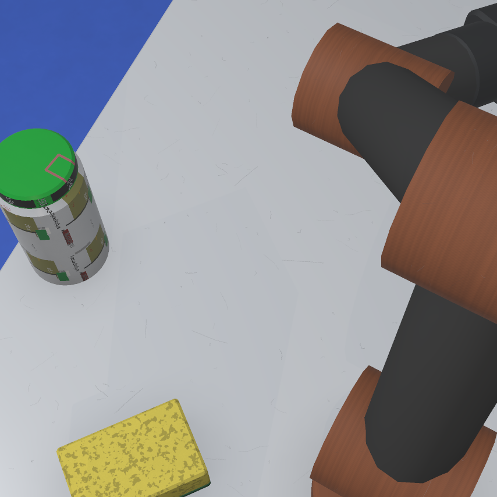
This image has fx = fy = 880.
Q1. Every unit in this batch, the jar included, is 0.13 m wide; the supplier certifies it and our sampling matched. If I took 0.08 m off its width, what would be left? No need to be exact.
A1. 0.05 m.

